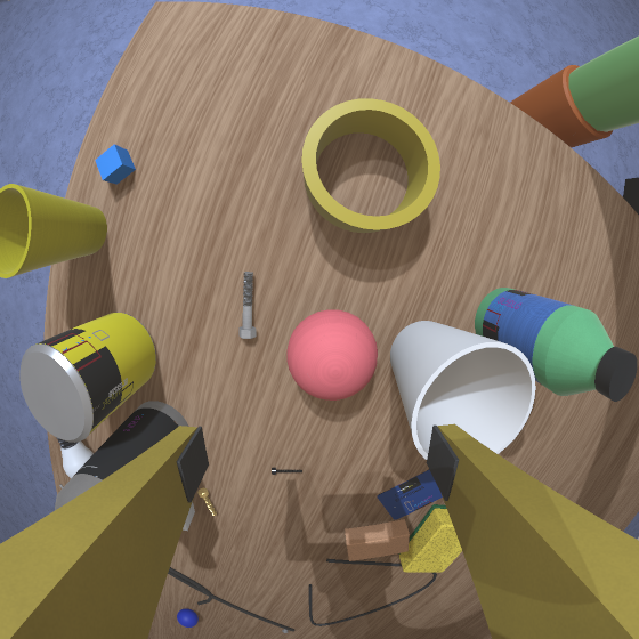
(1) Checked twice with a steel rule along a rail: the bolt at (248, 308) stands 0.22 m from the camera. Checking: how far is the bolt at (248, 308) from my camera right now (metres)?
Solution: 0.22
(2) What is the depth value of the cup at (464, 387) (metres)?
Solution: 0.21
